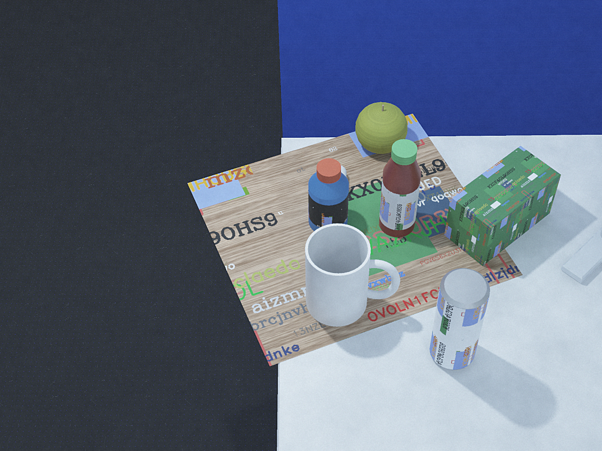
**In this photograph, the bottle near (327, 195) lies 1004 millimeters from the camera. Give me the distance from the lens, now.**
1004 millimeters

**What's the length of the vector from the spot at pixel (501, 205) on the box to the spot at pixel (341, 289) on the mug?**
Approximately 194 millimeters

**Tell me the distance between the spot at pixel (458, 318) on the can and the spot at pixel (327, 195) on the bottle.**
Approximately 206 millimeters

